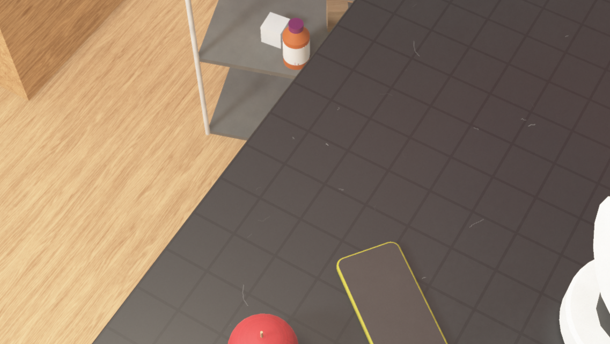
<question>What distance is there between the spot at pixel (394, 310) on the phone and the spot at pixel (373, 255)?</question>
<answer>roughly 67 mm</answer>
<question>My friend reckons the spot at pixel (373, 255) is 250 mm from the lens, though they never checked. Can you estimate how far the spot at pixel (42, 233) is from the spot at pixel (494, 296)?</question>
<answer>Straight line: 1321 mm.</answer>
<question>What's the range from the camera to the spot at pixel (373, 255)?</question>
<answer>Close to 1023 mm.</answer>
